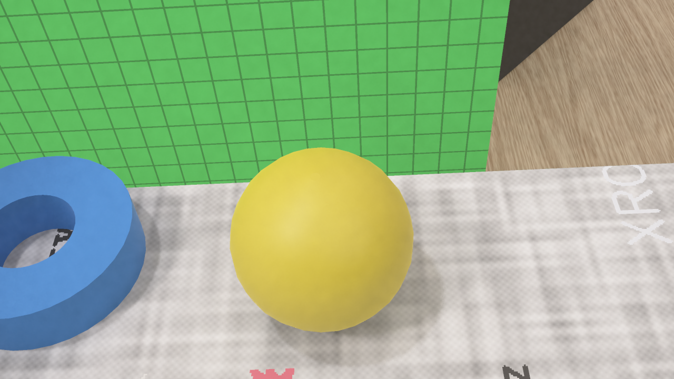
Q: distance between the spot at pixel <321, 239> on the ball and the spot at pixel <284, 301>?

2.2 cm.

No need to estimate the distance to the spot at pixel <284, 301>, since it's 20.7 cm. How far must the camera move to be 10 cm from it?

10.7 cm.

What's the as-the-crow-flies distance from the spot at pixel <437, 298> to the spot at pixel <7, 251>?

15.5 cm.

